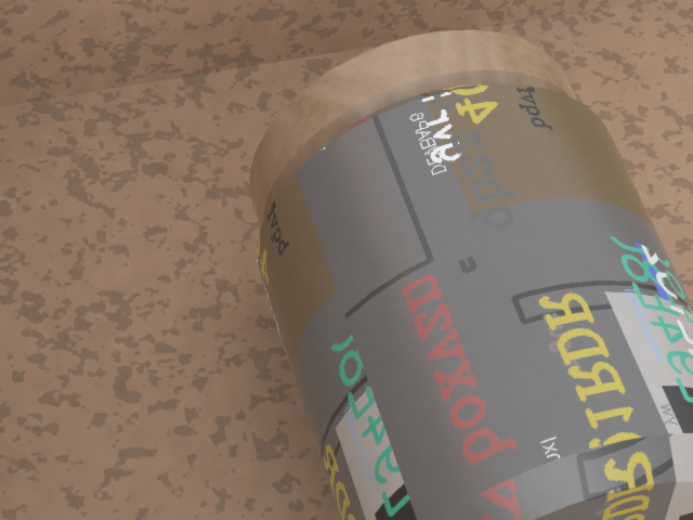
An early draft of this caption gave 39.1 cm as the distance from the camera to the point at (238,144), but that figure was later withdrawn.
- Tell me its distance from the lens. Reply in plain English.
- Roughly 43.5 cm.
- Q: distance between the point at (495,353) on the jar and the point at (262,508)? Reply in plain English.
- ~8.6 cm
